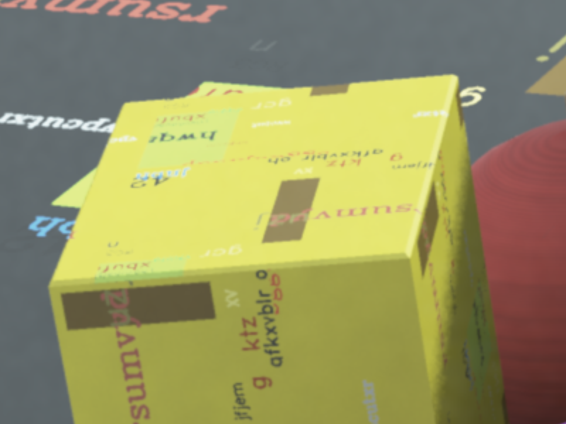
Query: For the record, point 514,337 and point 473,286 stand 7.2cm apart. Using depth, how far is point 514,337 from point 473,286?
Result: 7.2cm
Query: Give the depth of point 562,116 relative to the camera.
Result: 92.7cm
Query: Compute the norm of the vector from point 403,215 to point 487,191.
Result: 12.2cm
